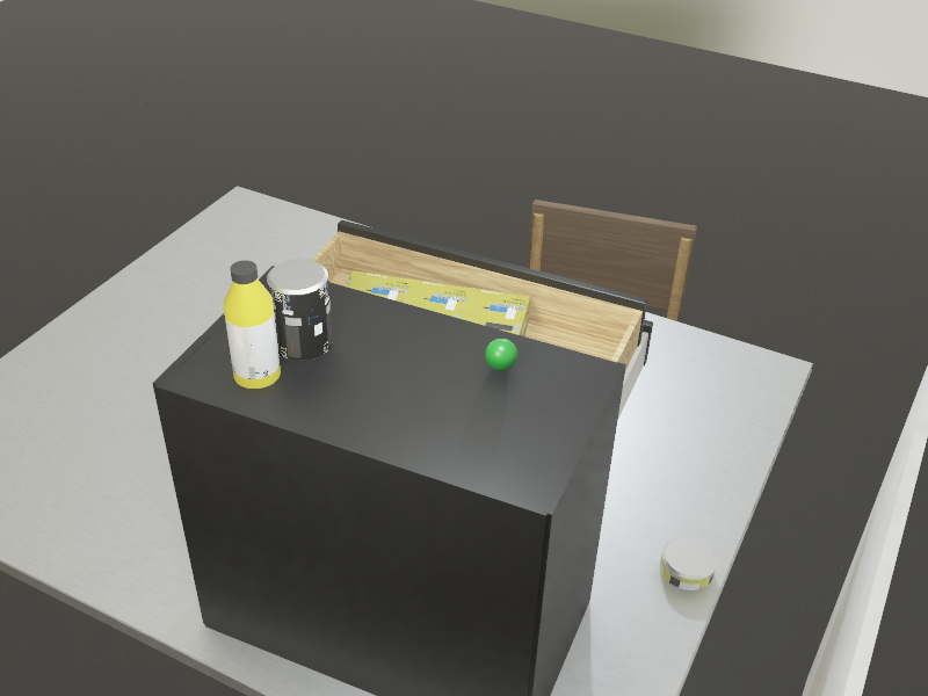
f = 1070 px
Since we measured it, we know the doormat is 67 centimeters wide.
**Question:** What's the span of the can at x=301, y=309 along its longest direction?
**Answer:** about 12 centimeters

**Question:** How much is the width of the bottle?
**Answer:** about 6 centimeters

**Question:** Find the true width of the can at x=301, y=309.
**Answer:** about 7 centimeters

